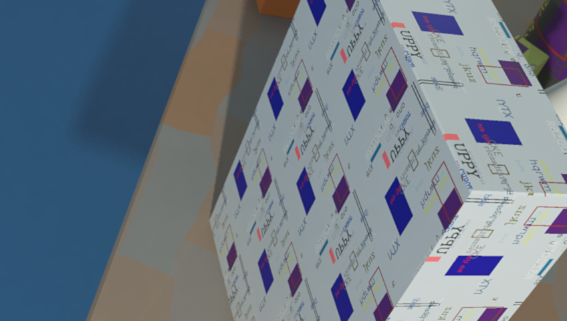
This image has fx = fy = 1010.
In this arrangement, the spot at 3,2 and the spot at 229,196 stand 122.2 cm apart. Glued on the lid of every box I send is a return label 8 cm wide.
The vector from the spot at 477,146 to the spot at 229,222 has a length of 21.8 cm.
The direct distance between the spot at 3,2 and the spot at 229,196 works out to 122.2 cm.
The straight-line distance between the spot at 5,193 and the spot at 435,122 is 111.4 cm.
